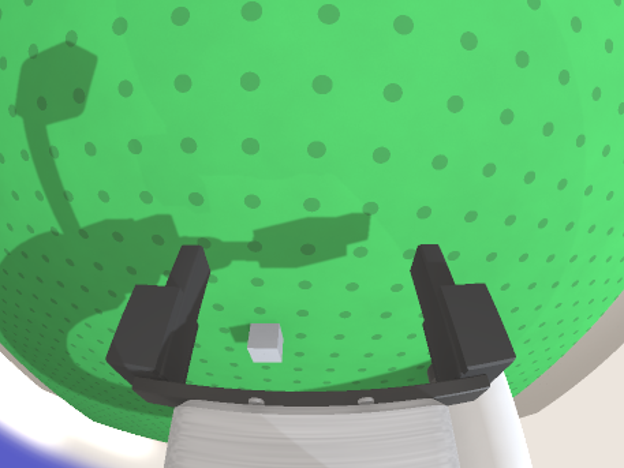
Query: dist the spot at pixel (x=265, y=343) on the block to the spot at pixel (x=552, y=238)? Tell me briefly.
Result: Looks like 23.5 cm.
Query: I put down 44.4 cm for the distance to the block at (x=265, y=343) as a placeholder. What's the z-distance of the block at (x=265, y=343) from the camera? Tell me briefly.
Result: 22.4 cm.
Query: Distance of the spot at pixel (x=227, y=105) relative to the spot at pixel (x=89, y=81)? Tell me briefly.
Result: I get 8 cm.
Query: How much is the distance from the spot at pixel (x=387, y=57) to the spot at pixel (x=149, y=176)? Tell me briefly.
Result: Straight line: 13.8 cm.
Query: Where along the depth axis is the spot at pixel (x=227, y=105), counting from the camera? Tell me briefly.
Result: It's about 13.3 cm away.
